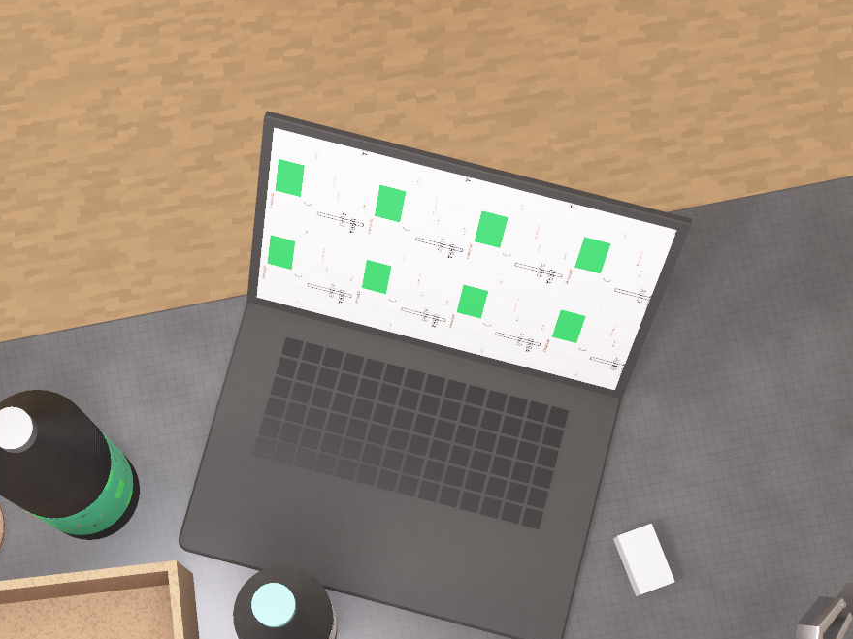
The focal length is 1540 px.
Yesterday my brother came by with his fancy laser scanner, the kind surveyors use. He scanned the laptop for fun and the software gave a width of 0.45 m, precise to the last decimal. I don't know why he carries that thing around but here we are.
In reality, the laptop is 0.45 m wide.
